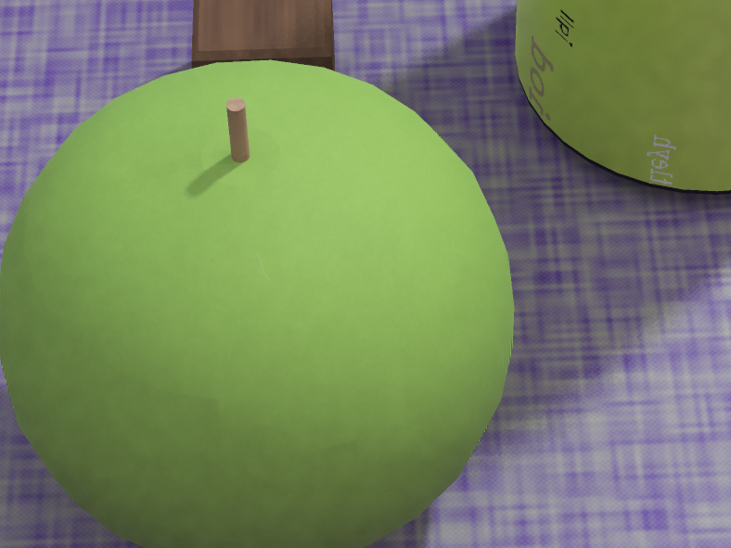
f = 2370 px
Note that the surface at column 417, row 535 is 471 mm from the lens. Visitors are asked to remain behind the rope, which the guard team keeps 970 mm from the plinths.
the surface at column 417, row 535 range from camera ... 471 mm
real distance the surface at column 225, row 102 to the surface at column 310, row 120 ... 16 mm
